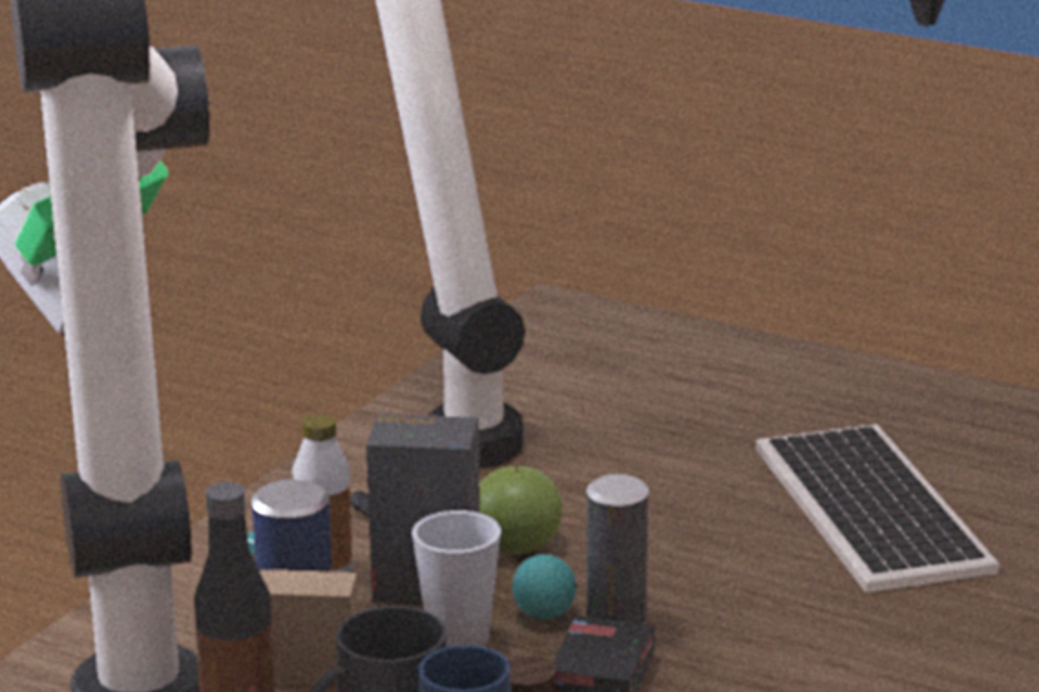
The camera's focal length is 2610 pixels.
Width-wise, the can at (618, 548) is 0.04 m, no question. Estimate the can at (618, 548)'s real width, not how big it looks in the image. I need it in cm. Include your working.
Actual size = 4.0 cm (given)
Answer: 4.0 cm
